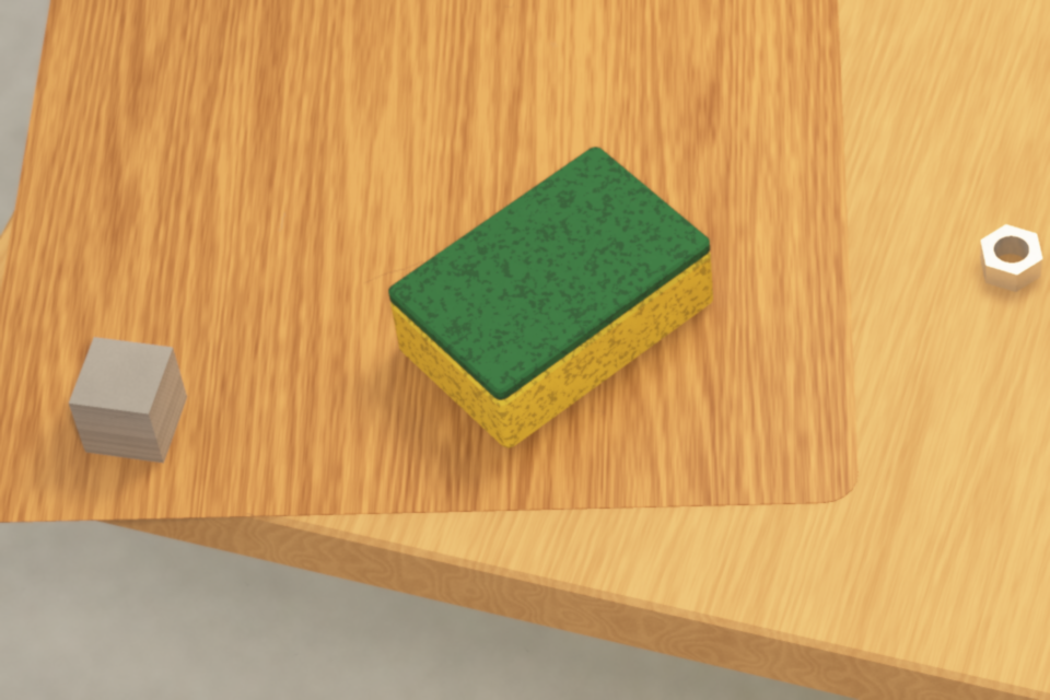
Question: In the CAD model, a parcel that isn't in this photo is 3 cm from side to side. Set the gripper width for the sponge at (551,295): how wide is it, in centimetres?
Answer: Approx. 6.8 cm.

